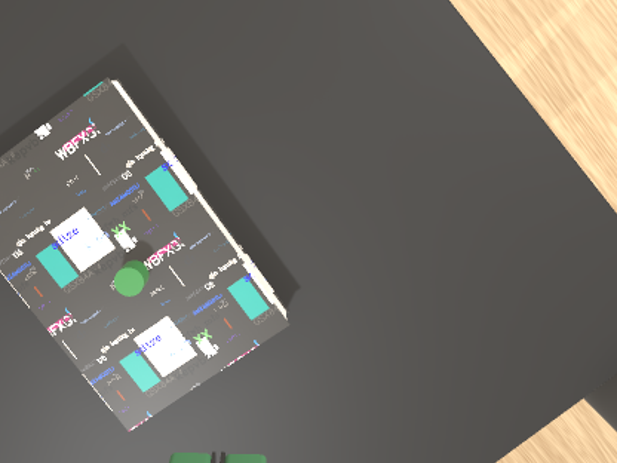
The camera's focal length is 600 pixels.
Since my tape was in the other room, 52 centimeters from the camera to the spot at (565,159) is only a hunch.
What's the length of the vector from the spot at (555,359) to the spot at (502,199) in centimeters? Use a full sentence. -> The segment joining the spot at (555,359) and the spot at (502,199) has a length of 14.1 centimeters.
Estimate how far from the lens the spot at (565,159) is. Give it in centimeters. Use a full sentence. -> Along the camera's viewing axis, the spot at (565,159) is 47.1 centimeters out.
